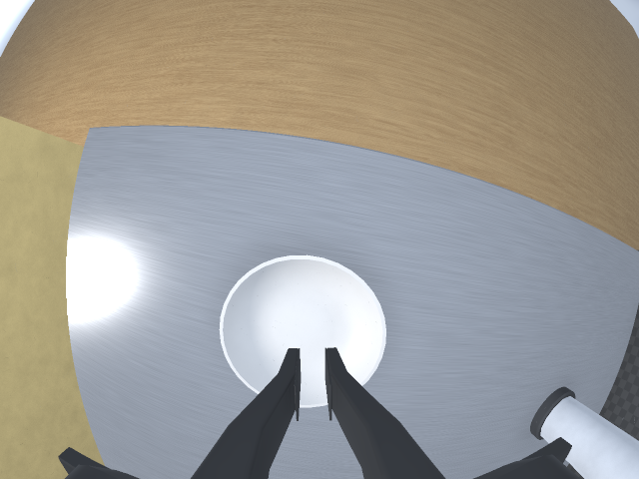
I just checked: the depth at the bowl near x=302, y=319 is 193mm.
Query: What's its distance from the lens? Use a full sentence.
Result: The range from the camera to the bowl near x=302, y=319 is 193mm.
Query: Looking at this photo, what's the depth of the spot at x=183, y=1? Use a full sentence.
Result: In camera coordinates, the spot at x=183, y=1 has a depth of 718mm.
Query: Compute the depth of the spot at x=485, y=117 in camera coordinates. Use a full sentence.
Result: Relative to the camera, the spot at x=485, y=117 sits at a depth of 729mm.
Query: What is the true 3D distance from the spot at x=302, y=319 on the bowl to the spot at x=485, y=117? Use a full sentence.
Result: The direct distance between the spot at x=302, y=319 on the bowl and the spot at x=485, y=117 works out to 949mm.
